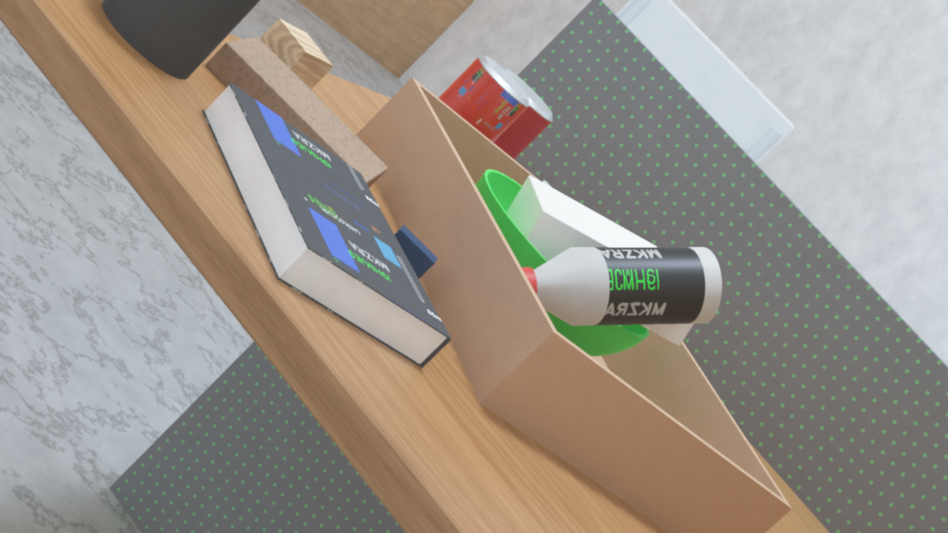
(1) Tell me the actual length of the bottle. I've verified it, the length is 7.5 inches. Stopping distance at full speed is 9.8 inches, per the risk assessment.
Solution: 7.5 inches.
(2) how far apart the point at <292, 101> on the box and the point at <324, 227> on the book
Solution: 11.4 inches.
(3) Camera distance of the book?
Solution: 57 inches.
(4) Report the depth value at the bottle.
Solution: 65.8 inches.
